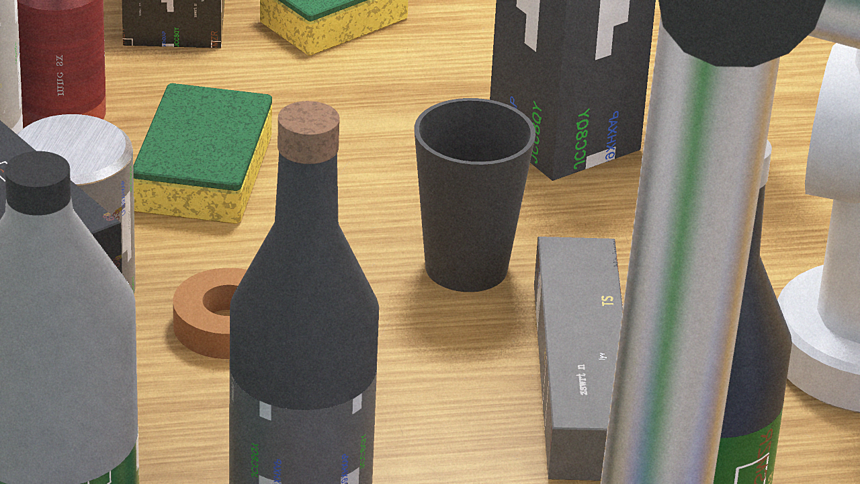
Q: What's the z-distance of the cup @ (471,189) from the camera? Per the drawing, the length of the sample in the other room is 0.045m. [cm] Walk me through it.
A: Physical size ≈ 11.9 cm
Endpoints: (472, 98), (487, 289)
Size in the image = sqrt((487 - 472)^2 + (289 - 98)^2) = 192 px
Focal length ≈ 2890 px
Depth = focal length * physical size / size in the image = 2890 * 11.9 / 192 = 179.1 cm
